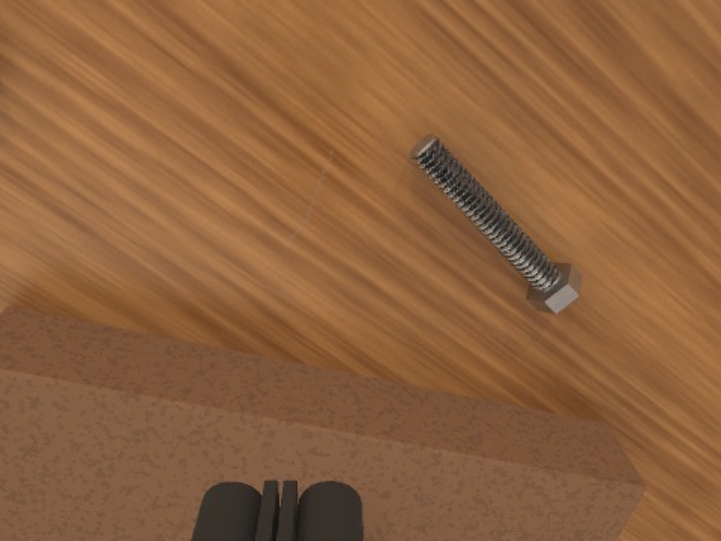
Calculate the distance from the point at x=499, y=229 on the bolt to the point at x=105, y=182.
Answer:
9.6 cm
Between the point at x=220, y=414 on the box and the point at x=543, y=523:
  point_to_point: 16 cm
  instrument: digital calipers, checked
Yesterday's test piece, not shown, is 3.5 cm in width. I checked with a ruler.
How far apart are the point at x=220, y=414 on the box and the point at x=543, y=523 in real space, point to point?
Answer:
16 cm
